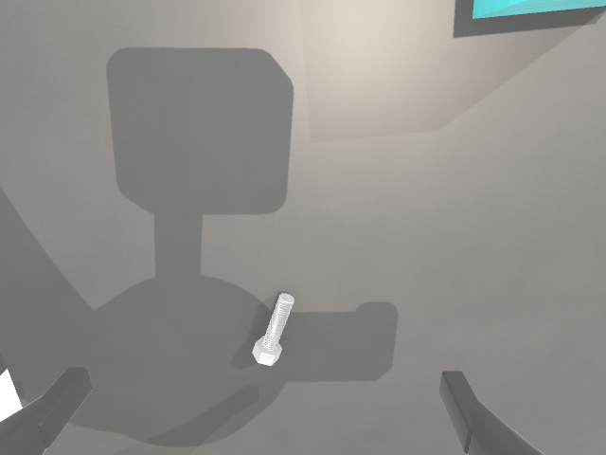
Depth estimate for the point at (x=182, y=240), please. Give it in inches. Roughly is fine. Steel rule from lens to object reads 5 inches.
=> The answer is 5 inches.
